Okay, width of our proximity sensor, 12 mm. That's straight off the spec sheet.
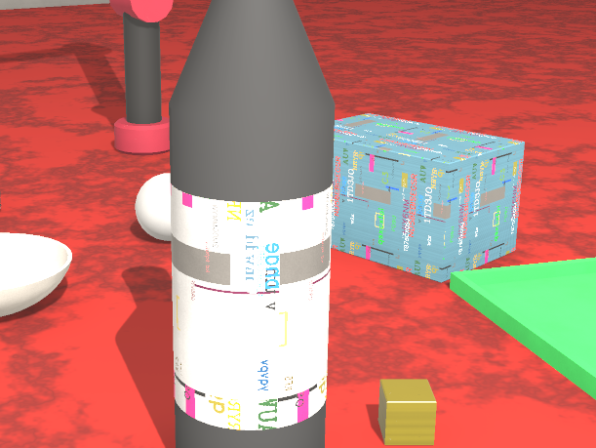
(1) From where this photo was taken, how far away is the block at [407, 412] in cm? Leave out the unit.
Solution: 51.1
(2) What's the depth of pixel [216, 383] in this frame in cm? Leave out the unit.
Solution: 44.5
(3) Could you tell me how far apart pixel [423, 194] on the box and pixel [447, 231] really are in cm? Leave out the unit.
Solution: 3.3
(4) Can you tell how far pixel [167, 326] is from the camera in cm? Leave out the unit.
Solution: 65.6
